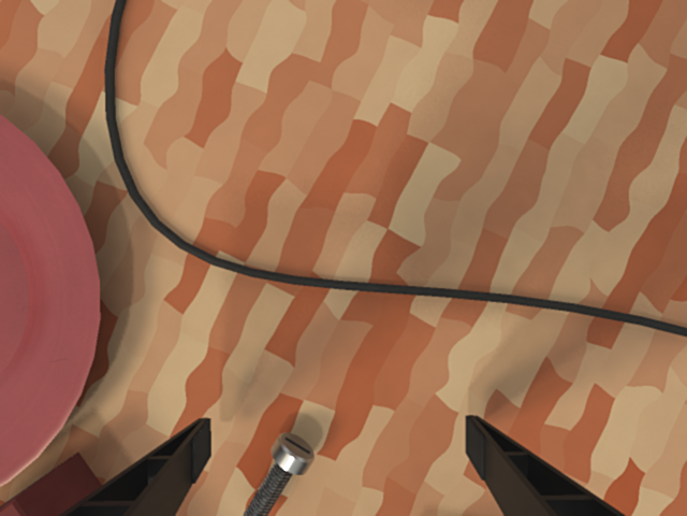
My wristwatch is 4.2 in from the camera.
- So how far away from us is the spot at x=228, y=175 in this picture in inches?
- 6.1 in.
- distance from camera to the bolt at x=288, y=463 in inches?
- 5.5 in.
